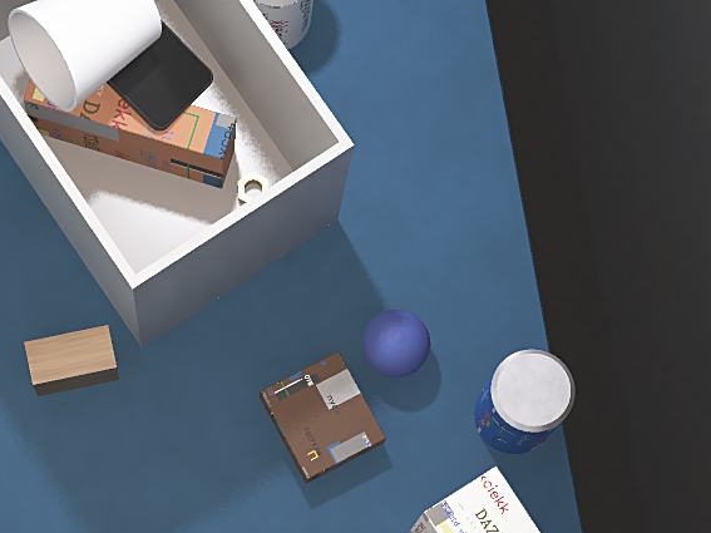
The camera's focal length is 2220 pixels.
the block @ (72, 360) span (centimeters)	7
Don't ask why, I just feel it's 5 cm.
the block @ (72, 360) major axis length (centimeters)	7
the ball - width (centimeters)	5
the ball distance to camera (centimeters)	181
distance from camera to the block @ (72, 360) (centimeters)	181
